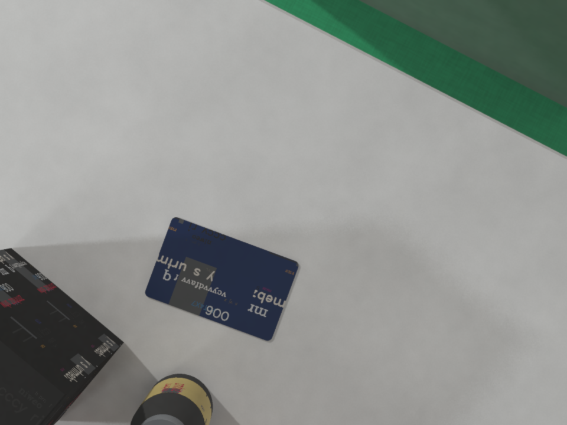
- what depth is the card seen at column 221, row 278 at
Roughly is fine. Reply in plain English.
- The range from the camera to the card seen at column 221, row 278 is 66 centimeters.
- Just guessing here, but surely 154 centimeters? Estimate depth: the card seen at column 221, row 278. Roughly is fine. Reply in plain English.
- Along the camera's viewing axis, the card seen at column 221, row 278 is 66 centimeters out.
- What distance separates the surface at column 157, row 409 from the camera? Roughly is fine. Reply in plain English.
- The surface at column 157, row 409 is at a depth of 57 centimeters.
